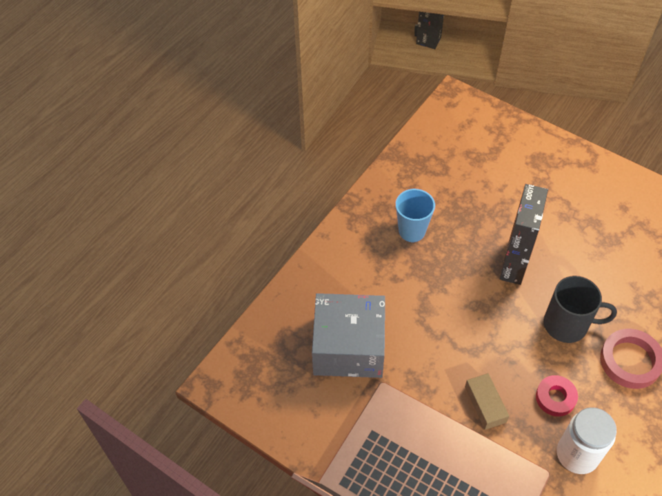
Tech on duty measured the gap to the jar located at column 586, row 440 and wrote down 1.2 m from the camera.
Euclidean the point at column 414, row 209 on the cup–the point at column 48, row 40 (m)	1.72
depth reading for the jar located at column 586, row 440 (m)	1.2
